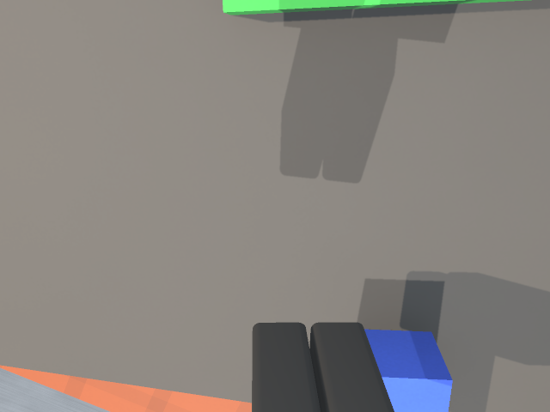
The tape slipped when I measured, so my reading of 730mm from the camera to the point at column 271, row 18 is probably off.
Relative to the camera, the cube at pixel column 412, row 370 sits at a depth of 116mm.
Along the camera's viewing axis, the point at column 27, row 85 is 117mm out.
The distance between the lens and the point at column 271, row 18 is 110mm.
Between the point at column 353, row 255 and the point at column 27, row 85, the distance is 88mm.
